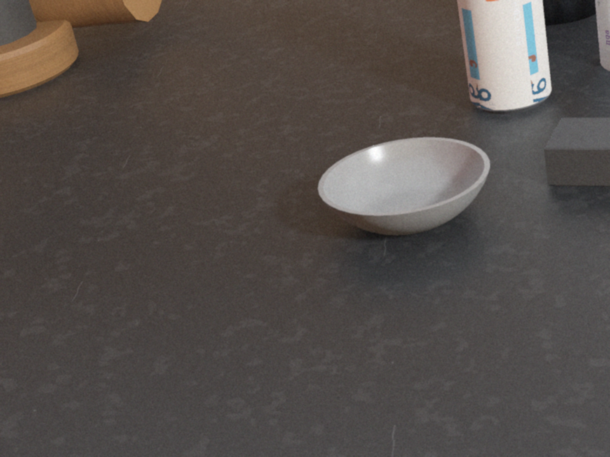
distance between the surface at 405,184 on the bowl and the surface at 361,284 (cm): 10.3
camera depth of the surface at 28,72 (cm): 104.9
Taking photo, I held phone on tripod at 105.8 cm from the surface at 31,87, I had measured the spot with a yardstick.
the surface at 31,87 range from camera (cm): 105.8
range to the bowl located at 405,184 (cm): 75.9
